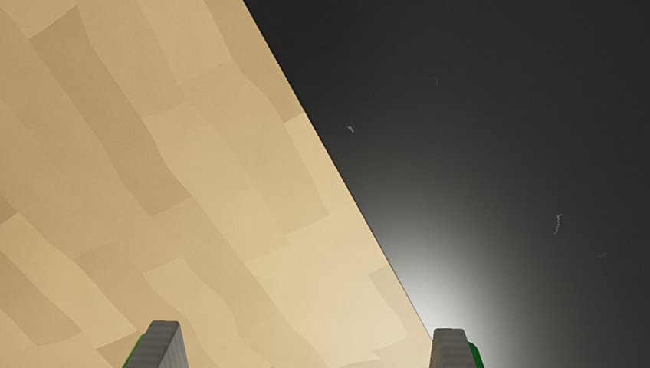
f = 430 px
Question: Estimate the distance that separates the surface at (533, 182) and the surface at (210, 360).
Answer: Roughly 15.3cm in a straight line.

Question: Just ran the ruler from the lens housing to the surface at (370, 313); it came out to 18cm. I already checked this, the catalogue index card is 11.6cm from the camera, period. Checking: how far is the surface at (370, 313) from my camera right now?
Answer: 18cm from the camera.

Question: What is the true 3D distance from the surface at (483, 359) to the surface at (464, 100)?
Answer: It comes to 12.1cm.

